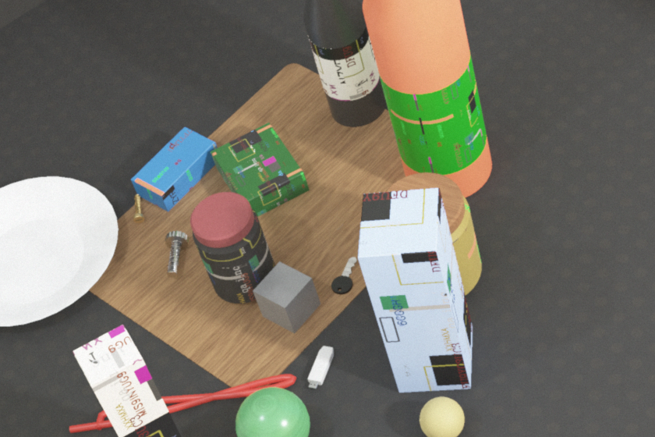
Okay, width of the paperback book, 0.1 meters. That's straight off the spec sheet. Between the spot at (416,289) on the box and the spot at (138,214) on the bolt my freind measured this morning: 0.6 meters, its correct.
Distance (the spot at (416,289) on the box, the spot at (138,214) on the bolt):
0.6 meters
